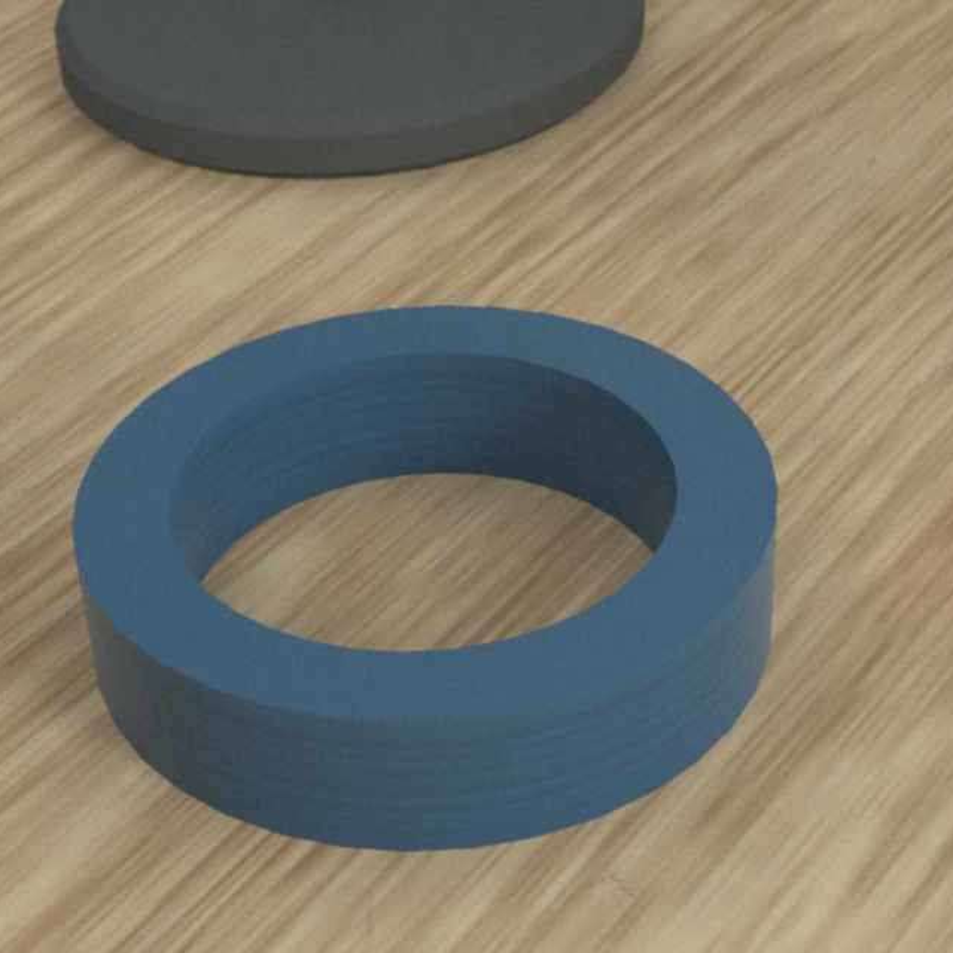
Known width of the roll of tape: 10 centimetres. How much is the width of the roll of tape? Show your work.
Physical size ≈ 10.0 cm, as given
No estimate is needed, so the answer is 10.0 cm.
